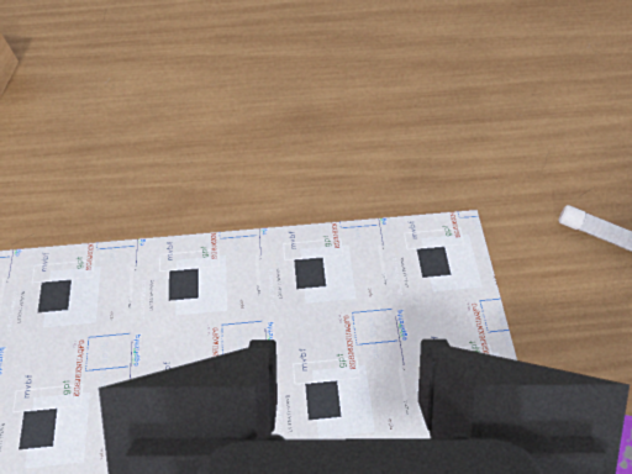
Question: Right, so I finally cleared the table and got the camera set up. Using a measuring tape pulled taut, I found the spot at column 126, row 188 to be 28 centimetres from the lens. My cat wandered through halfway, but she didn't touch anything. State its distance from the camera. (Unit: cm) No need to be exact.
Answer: 28 centimetres

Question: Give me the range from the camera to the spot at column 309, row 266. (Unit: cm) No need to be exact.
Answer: 26 centimetres

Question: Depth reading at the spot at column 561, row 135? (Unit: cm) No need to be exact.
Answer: 30 centimetres

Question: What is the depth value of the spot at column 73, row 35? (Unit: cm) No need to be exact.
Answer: 33 centimetres

